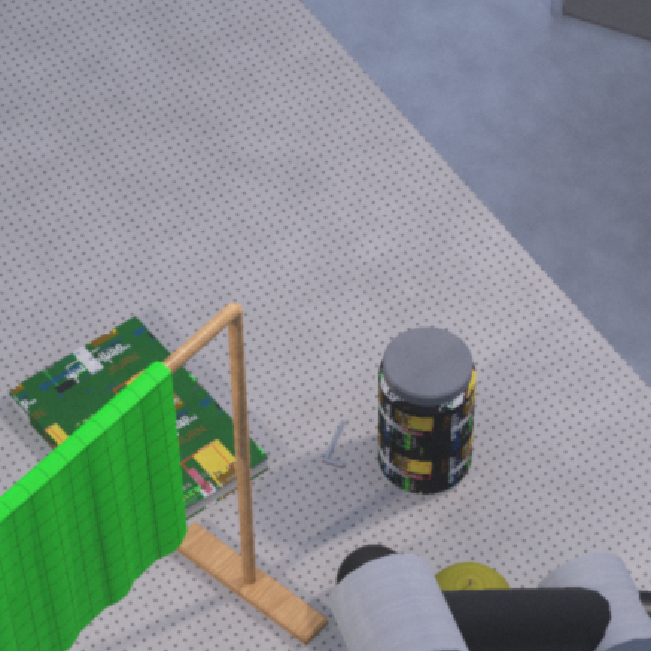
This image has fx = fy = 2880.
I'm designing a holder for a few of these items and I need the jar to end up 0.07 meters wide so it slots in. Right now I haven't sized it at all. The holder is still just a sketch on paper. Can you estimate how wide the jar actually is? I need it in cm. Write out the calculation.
Depth ≈ 255.6 cm
Opposite edges: (379, 410), (472, 410)
Apparent span = 472 − 379 = 93 px
Physical span = depth × apparent span / focal length = 255.6 × 93 / 2880 = 8.3 cm
